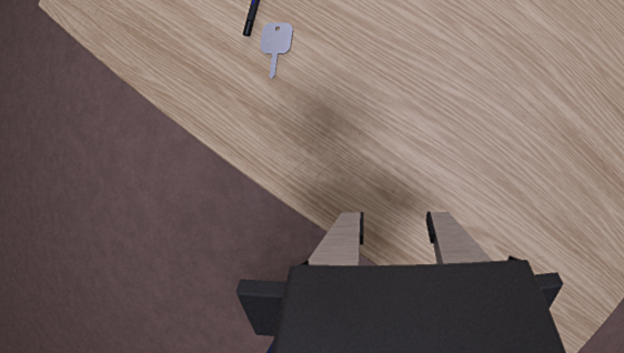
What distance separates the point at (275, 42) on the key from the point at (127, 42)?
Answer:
Roughly 0.176 meters.
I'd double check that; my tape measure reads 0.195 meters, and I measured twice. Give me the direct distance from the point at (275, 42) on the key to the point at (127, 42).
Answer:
I get 0.195 meters.
